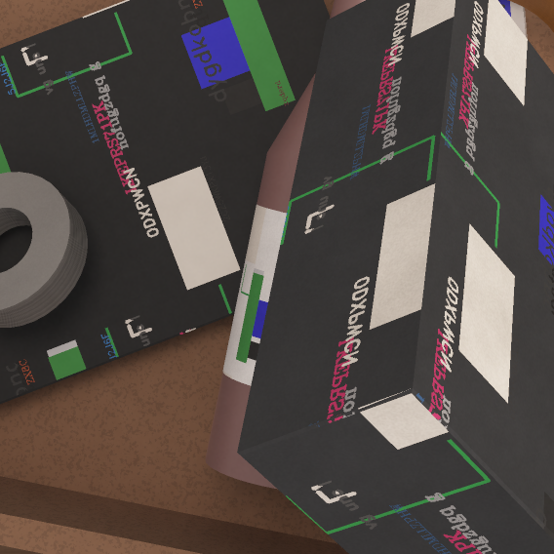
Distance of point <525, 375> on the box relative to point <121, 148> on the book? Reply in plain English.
The direct distance between point <121, 148> on the book and point <525, 375> on the box works out to 32 centimeters.
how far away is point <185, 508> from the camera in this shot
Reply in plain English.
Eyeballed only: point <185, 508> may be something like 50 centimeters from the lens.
The range from the camera to point <185, 508> is 75.1 centimeters.
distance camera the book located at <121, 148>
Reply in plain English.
Measured from the camera, the book located at <121, 148> is 72.7 centimeters away.
